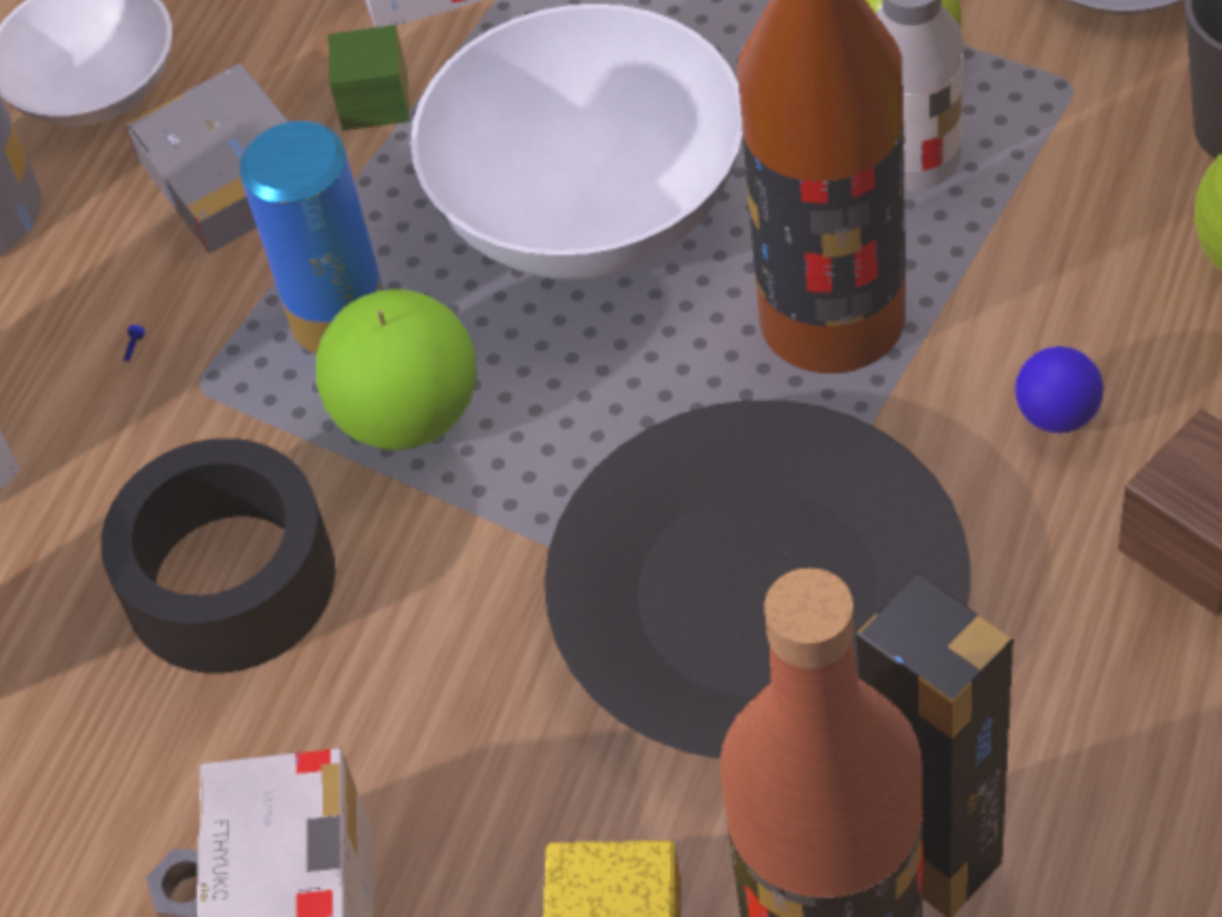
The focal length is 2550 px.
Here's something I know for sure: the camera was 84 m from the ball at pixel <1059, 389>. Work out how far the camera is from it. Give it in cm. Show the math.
84 m can't be right, so I'll go by the picture.
Physical span ≈ 4.0 cm
Opposite edges: (1017, 389), (1102, 389)
Span in the image = 1102 - 1017 = 85 px
Depth = focal length × physical span / span in the image = 2550 × 4.0 / 85 = 120.0 cm
